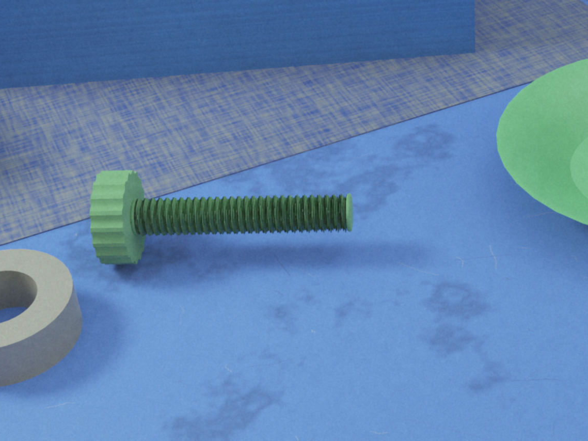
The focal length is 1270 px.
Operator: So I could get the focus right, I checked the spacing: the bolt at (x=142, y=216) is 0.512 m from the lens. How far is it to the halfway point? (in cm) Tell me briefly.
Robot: That comes to 25.6 cm.
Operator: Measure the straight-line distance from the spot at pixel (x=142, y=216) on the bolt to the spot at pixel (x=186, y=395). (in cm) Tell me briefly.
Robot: I get 8.6 cm.
